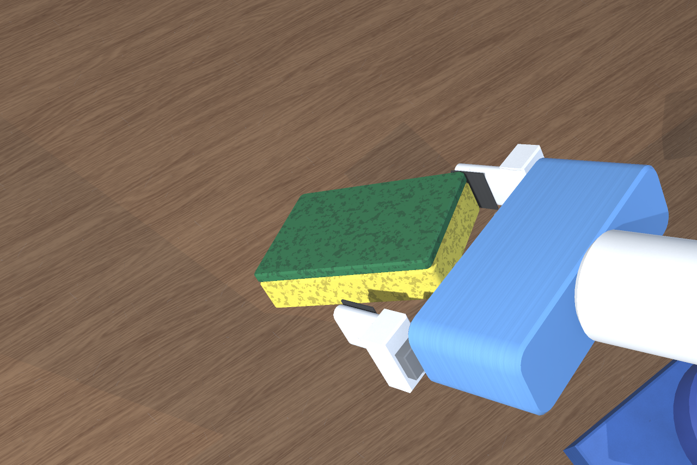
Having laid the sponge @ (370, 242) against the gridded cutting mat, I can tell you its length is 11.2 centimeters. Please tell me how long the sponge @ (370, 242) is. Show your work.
Real span ~ 11.2 cm (from the question)
No estimate is needed, so the answer is 11.2 cm.
